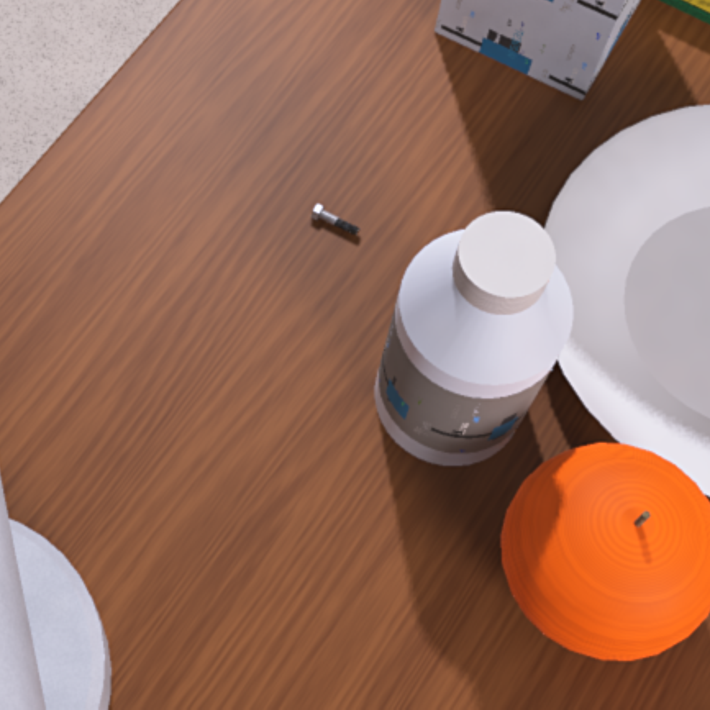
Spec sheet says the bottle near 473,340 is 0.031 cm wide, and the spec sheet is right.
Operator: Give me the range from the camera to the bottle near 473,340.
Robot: ~42.4 cm.
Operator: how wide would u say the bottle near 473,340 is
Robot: That 0.031 cm doesn't fit this picture. I'd estimate 5.5 cm.
